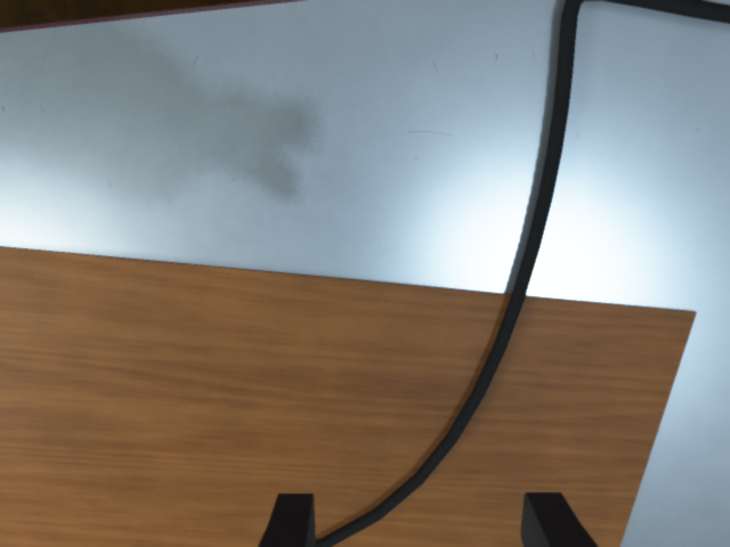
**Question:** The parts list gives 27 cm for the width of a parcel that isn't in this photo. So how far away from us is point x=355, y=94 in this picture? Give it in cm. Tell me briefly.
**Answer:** Seen from the camera, point x=355, y=94 lies at a depth of 21 cm.

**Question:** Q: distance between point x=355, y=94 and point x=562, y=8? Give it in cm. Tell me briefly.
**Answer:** The vector from point x=355, y=94 to point x=562, y=8 has a length of 9 cm.

